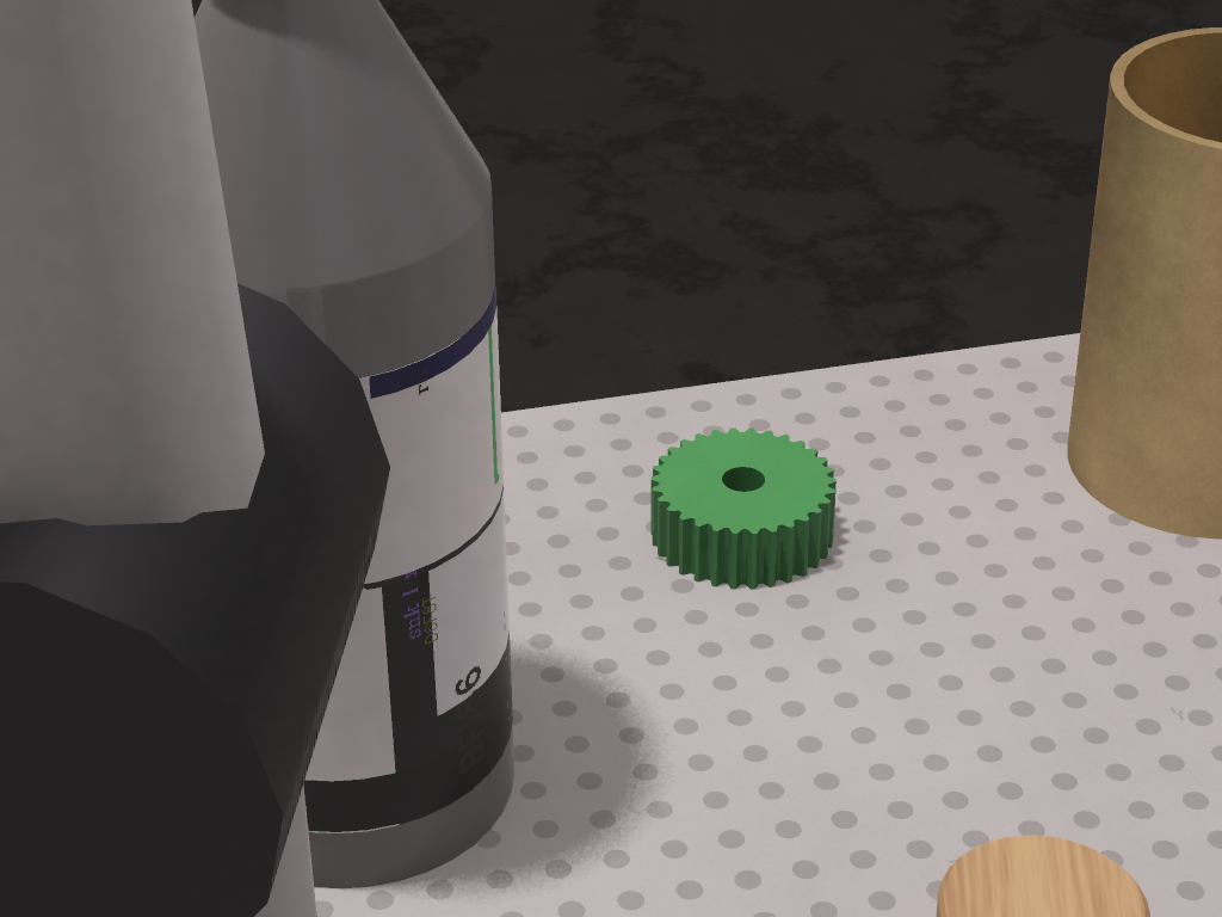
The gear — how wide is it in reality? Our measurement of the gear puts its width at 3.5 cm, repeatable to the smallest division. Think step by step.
True span = 3.5 cm (from the question)
No estimate is needed, so the answer is 3.5 cm.
